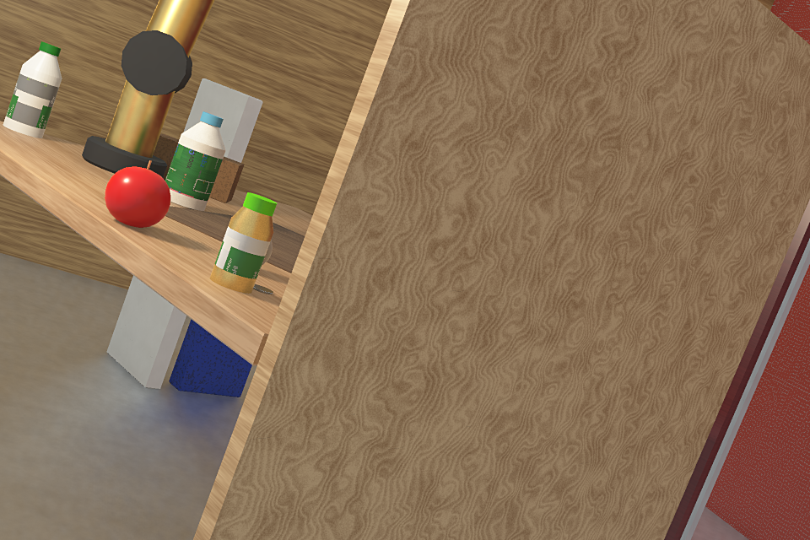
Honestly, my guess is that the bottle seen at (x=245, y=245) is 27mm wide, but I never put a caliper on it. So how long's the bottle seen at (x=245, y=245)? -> Approx. 92mm
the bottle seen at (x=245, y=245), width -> Approx. 41mm
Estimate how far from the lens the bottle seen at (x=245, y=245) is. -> Approx. 930mm
